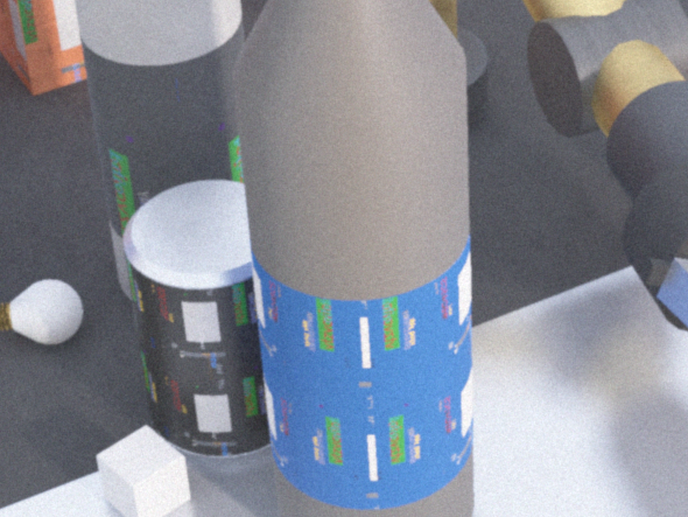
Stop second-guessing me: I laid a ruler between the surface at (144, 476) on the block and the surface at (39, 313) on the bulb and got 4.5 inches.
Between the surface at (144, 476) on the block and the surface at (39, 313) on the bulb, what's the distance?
That's given as 4.5 inches.

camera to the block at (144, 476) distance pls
It's 31 inches away.

